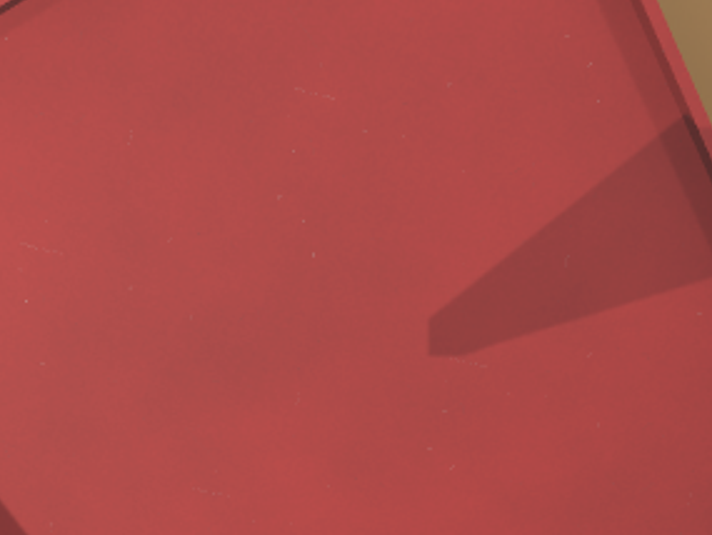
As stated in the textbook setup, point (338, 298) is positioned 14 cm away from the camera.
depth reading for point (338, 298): 14 cm
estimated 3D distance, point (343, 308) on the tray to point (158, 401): 3.1 cm
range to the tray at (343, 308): 14 cm
